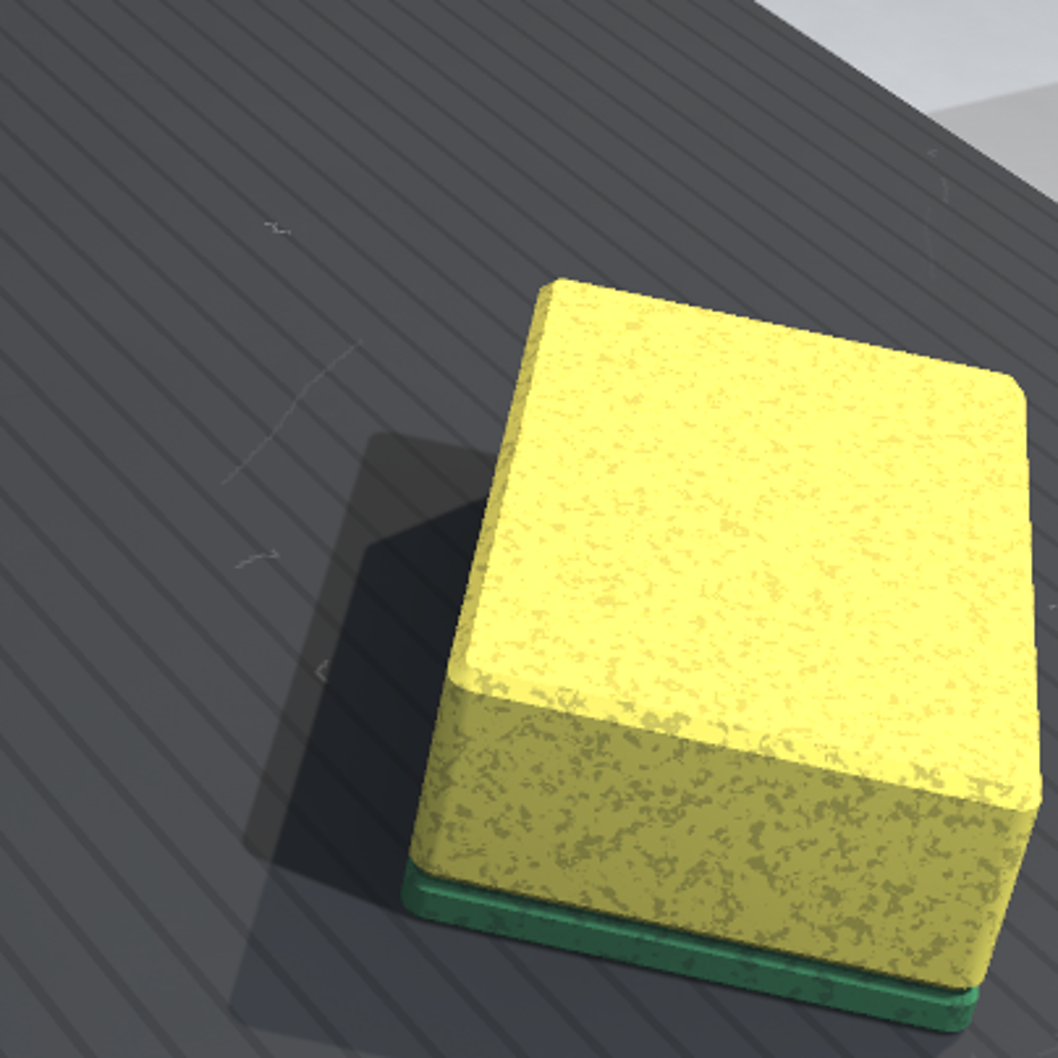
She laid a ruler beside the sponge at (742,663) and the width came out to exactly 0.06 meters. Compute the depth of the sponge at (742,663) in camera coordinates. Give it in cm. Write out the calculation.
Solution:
True span: about 6.0 cm, as given
Edges: (466, 592), (1034, 716)
Apparent span = sqrt((1034 - 466)^2 + (716 - 592)^2) = 581 px
Focal length: about 3380 px
Depth = focal length * true span / apparent span = 3380 * 6.0 / 581 = 34.9 cm
